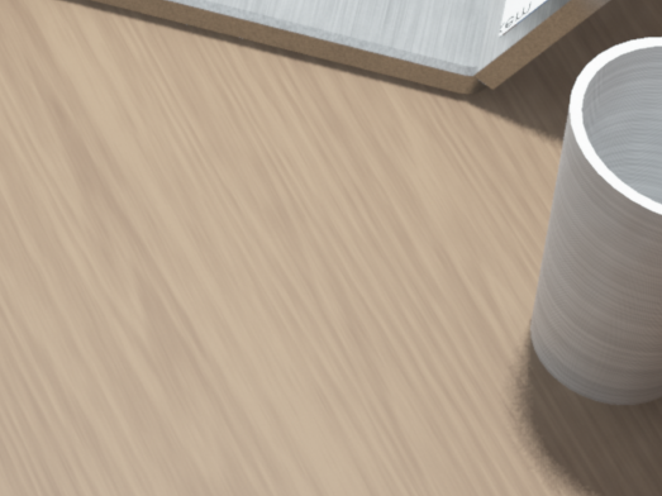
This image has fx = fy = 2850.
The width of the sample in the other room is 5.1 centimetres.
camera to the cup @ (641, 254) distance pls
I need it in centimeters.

75.3

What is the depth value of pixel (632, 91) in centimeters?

78.7

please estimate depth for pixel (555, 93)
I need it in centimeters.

88.9

